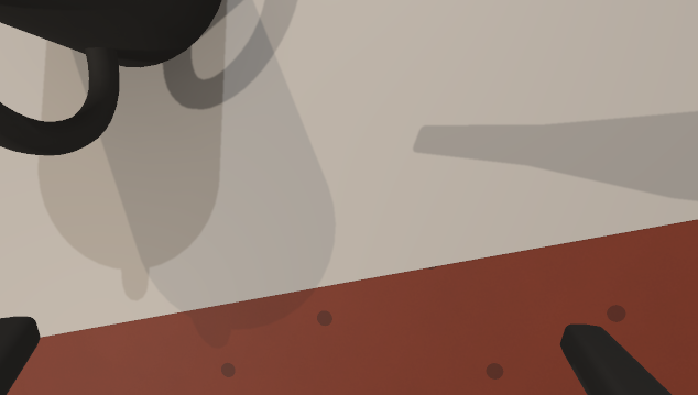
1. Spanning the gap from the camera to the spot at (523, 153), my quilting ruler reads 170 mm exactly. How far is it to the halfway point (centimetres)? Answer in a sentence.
It works out to 8.5 centimeters.
